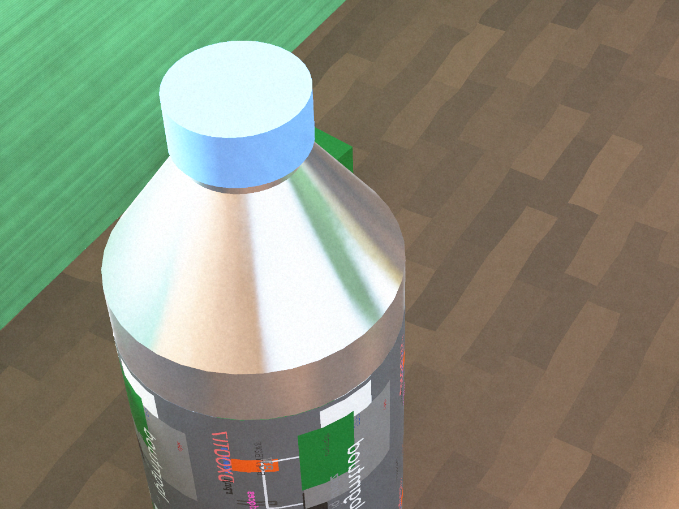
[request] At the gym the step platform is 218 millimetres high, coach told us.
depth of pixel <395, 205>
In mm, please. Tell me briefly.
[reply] The distance from the camera to pixel <395, 205> is 460 millimetres.
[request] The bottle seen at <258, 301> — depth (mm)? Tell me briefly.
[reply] The z-distance from the camera to the bottle seen at <258, 301> is 267 millimetres.
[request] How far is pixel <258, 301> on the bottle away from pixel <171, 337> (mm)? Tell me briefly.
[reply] The straight-line distance between pixel <258, 301> on the bottle and pixel <171, 337> is 21 millimetres.
